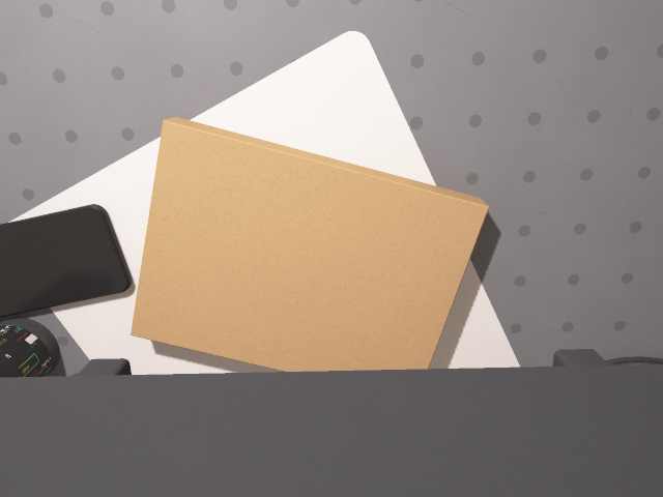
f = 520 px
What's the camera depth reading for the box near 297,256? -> about 38.1 cm
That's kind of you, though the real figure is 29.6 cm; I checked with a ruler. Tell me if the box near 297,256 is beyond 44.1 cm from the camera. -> nope
